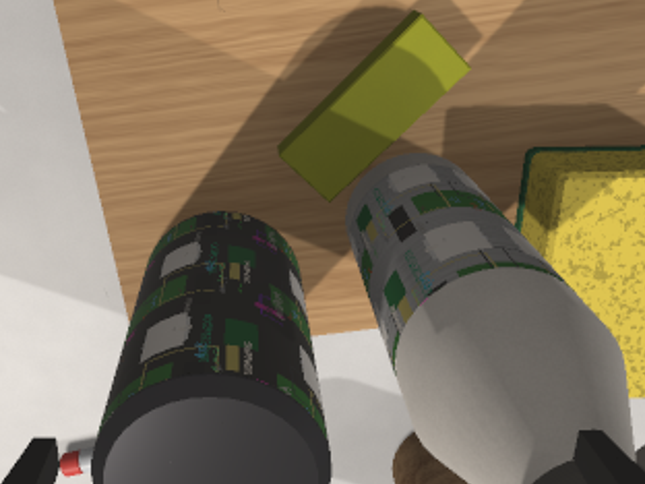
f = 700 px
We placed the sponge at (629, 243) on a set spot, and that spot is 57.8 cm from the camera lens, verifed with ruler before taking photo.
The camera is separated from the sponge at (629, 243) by 57.8 cm.
